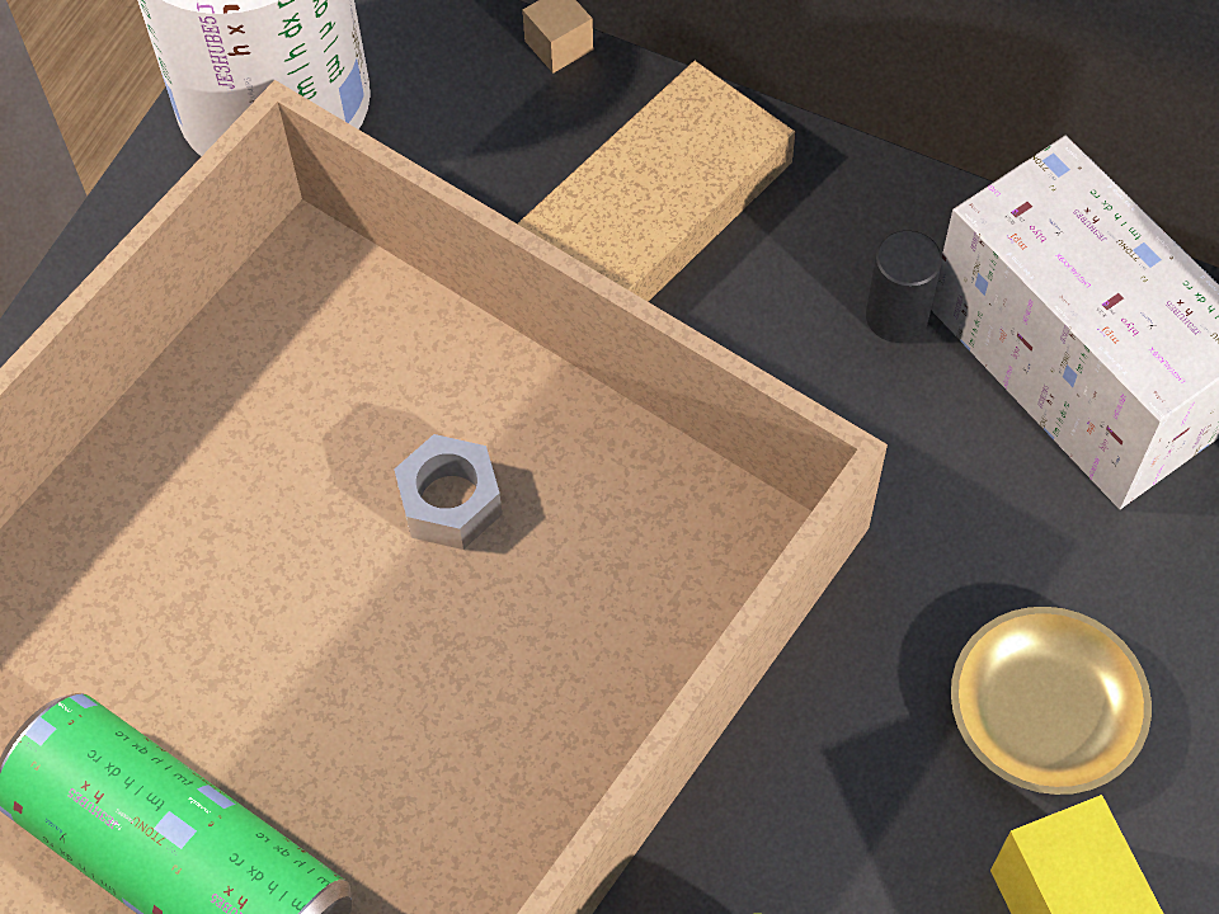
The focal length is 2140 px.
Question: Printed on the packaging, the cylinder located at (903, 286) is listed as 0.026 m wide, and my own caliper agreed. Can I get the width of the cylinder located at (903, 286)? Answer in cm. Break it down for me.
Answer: Physical size ≈ 2.6 cm, as given
No estimate is needed, so the answer is 2.6 cm.
